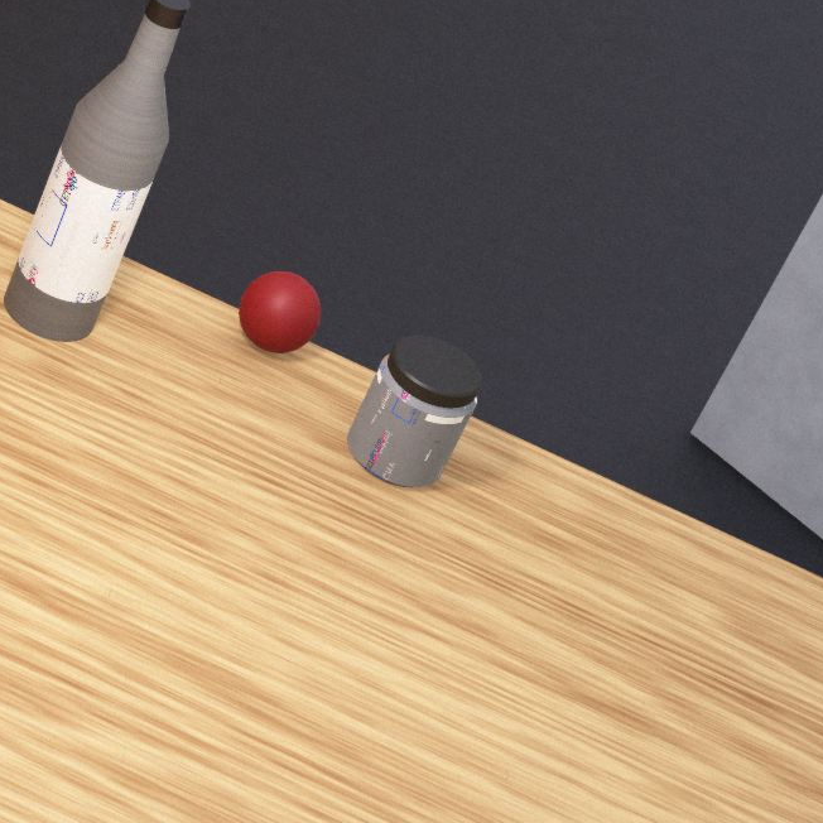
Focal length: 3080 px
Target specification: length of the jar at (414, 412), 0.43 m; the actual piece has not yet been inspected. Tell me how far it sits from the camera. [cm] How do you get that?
True size ~ 11.9 cm
Opposite edges: (381, 478), (449, 343)
Apparent size = sqrt((449 - 381)**2 + (478 - 343)**2) = 151 px
Depth = focal length * true size / apparent size = 3080 * 11.9 / 151 = 242.7 cm
